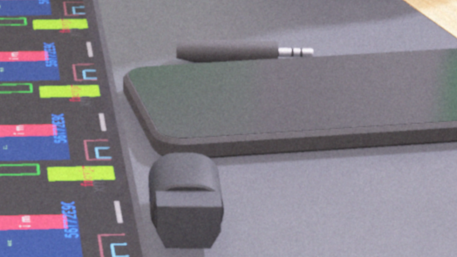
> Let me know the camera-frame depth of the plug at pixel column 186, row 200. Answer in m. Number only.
0.567
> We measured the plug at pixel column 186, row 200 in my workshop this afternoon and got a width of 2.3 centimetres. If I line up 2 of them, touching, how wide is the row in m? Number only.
0.046
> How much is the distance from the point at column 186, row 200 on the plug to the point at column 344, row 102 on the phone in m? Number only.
0.122
